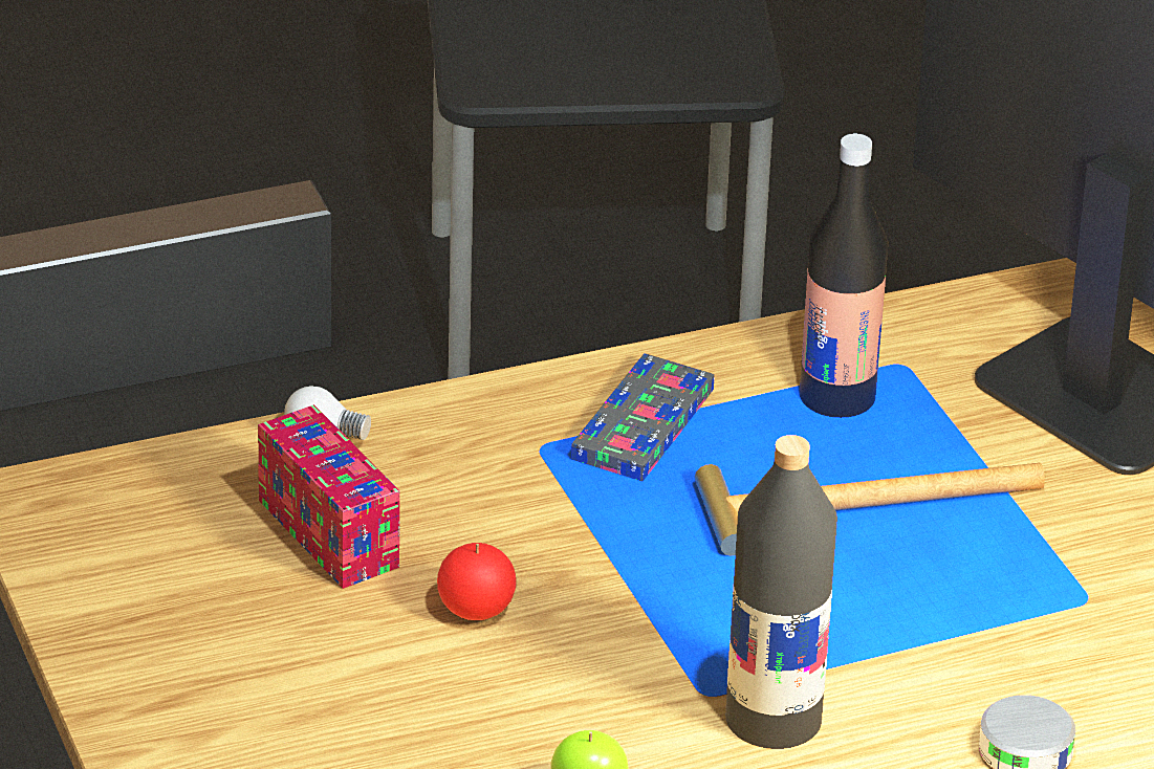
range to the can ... 4.27 m.
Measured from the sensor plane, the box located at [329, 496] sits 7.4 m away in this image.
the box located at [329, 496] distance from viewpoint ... 7.4 m.
